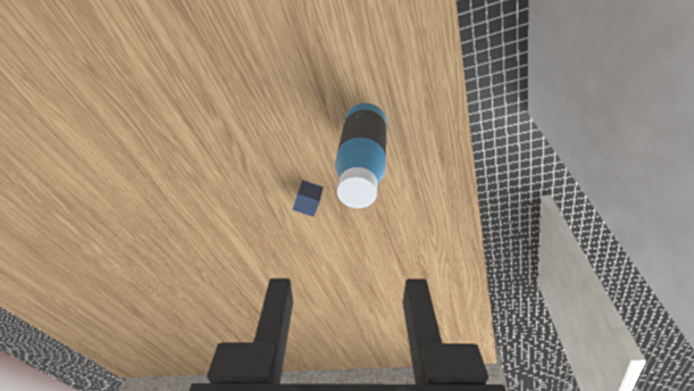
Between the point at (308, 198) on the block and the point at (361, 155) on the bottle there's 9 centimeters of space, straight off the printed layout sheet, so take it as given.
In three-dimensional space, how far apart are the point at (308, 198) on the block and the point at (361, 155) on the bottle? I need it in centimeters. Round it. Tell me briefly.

Straight line: 9 centimeters.

